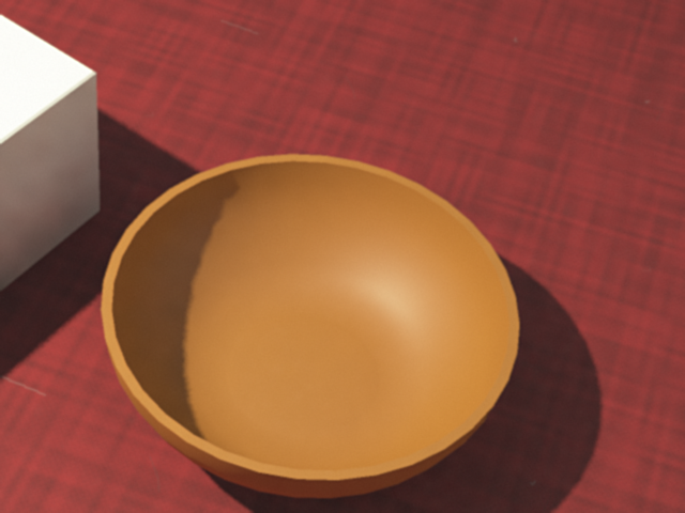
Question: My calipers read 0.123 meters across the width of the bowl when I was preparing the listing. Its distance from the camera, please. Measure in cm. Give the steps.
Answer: True span = 12.3 cm (from the question)
Edge pixels: (102, 309), (517, 343)
Span in pixels = √((517 − 102)² + (343 − 309)²) = 416 px
Focal length ≈ 1540 px
Depth = focal length × true span / span in pixels = 1540 × 12.3 / 416 = 45.5 cm
